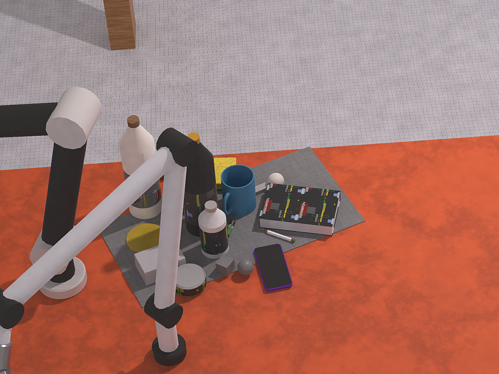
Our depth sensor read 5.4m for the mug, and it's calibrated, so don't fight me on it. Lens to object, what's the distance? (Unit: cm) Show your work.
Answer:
Depth = 540.0 cm (from the question)
Answer: 540.0 cm
